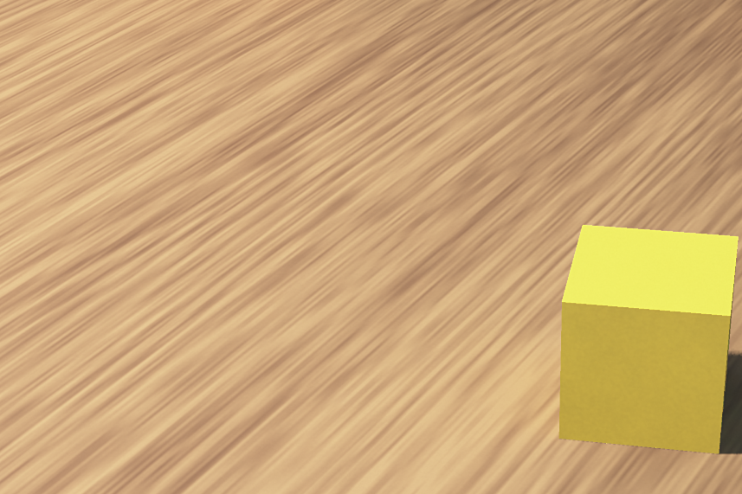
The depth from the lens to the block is 255 millimetres.
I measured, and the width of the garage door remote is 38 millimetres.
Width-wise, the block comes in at 26 millimetres.
